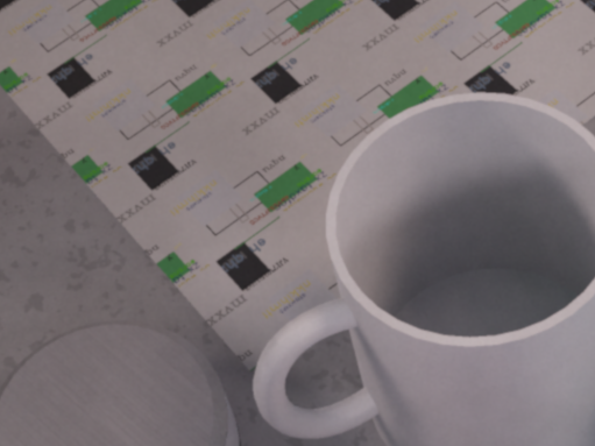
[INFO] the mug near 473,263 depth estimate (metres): 0.649
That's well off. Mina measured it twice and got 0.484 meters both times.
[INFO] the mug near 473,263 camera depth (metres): 0.484
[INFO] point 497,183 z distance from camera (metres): 0.451
